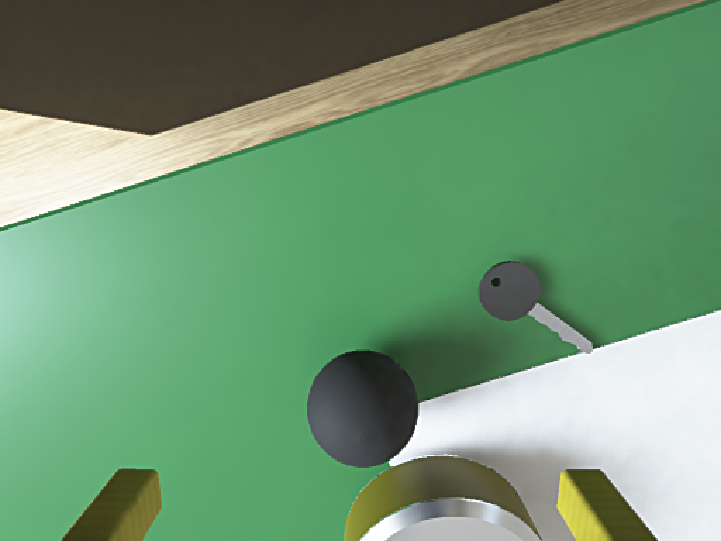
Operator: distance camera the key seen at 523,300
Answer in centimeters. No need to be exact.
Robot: approximately 18 cm
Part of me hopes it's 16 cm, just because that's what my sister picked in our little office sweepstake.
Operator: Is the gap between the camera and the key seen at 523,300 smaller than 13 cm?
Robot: no
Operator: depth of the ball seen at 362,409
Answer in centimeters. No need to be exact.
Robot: approximately 15 cm
